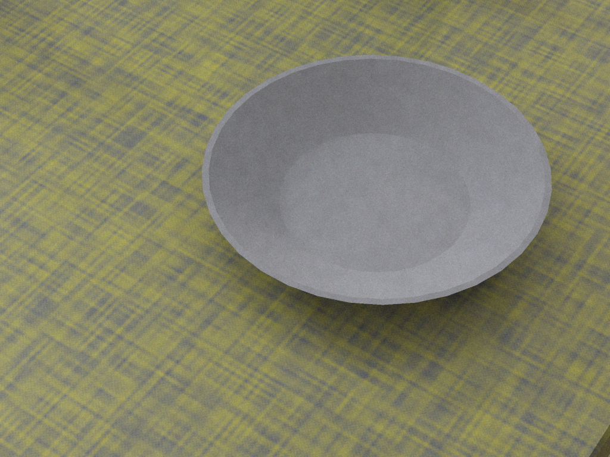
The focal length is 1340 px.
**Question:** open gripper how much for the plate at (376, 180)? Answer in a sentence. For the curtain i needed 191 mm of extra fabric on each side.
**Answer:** I'd say 153 mm.

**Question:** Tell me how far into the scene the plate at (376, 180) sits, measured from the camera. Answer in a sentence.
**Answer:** It's about 615 mm away.

